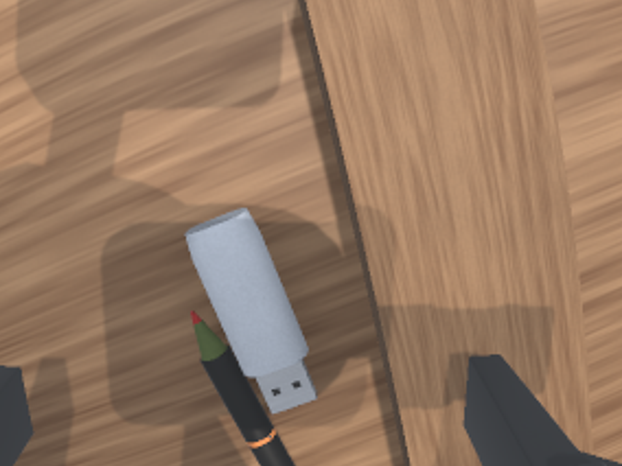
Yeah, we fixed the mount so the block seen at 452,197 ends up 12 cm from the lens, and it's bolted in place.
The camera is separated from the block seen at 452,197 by 12 cm.
